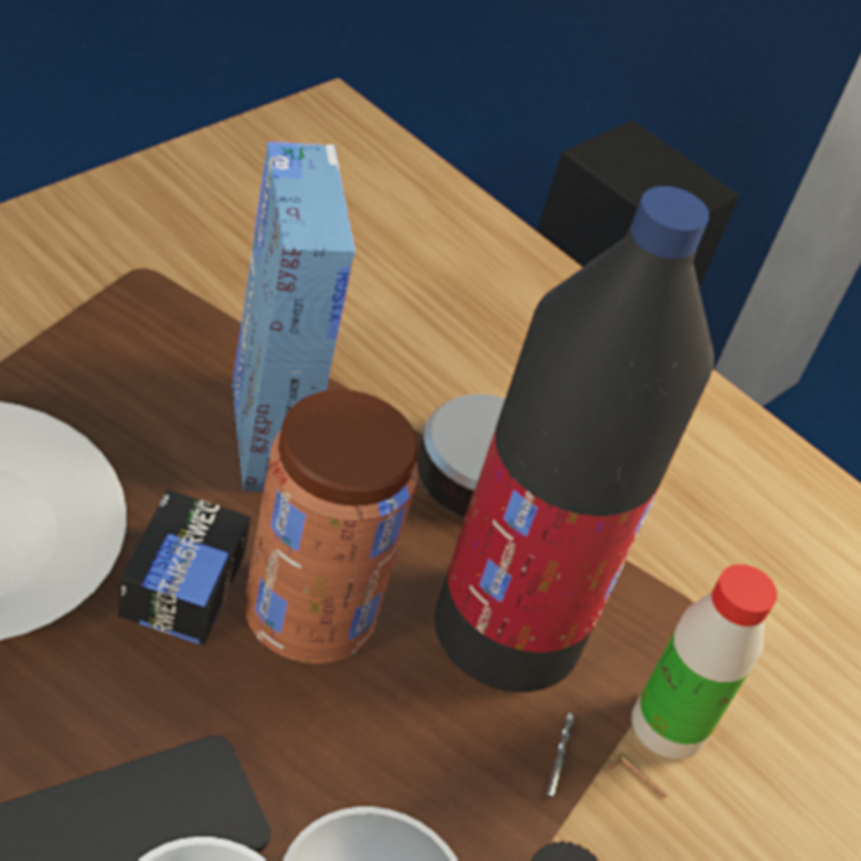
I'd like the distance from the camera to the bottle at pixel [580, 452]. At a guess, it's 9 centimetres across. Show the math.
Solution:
True size ~ 8.5 cm
Edges: (501, 410), (668, 465)
Size in the image = sqrt((668 - 501)**2 + (465 - 410)**2) = 176 px
Focal length ~ 1500 px
Depth = focal length * true size / size in the image = 1500 * 8.5 / 176 = 72.4 cm
